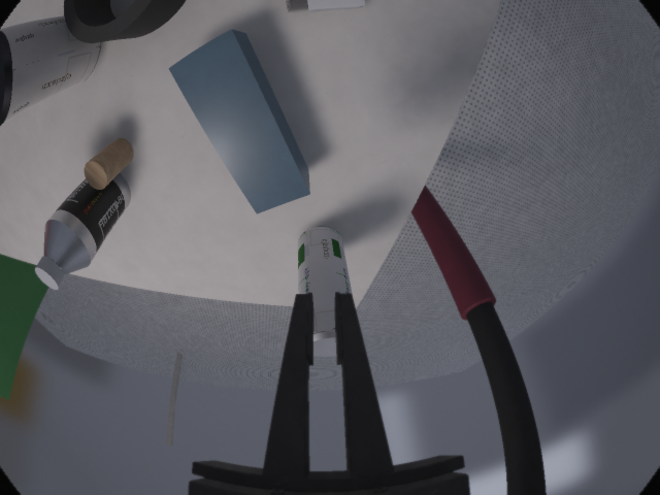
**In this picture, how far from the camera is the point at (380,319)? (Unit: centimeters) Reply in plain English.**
Estimated at 205.5 cm.

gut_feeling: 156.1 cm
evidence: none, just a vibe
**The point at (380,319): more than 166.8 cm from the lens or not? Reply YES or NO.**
YES.

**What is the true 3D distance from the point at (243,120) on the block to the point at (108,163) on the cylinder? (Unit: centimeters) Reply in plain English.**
Just about 13.6 cm.

